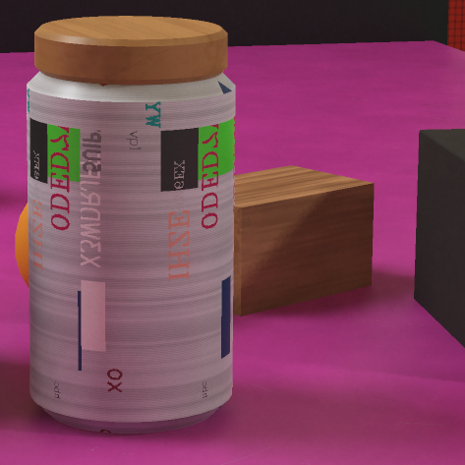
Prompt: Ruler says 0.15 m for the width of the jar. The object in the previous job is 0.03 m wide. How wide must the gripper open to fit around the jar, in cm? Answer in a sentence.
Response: Edge to edge, the jar spans 15 centimeters.

